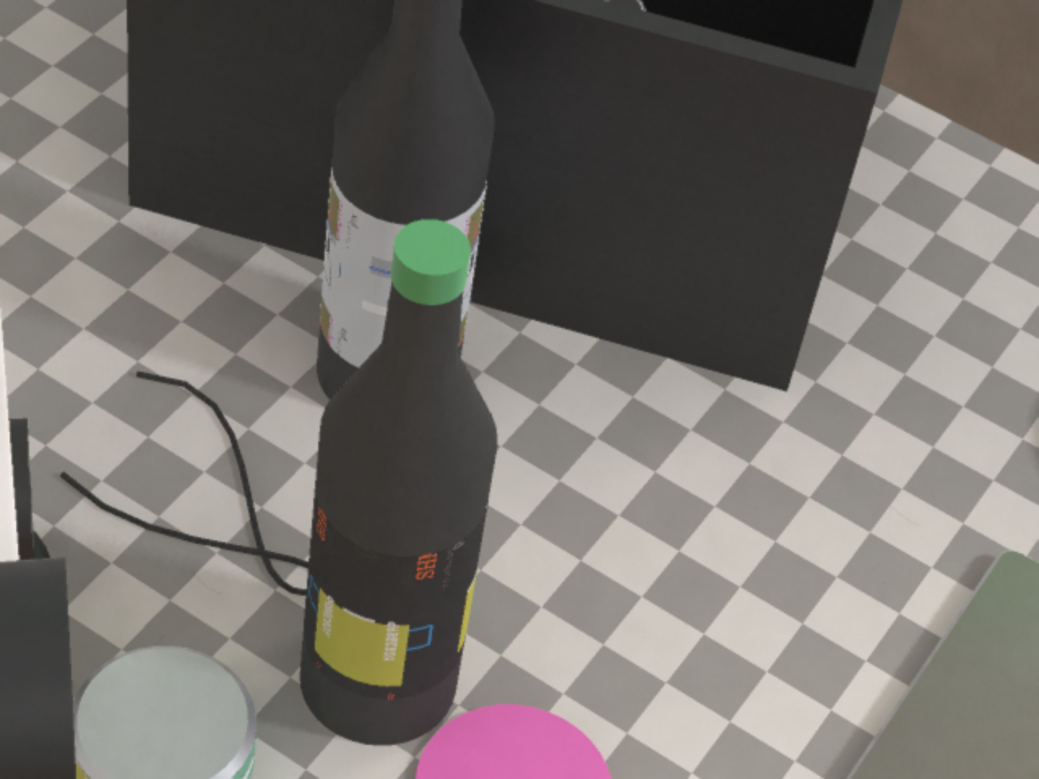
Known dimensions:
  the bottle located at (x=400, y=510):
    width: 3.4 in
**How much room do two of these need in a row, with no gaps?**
6.8 in

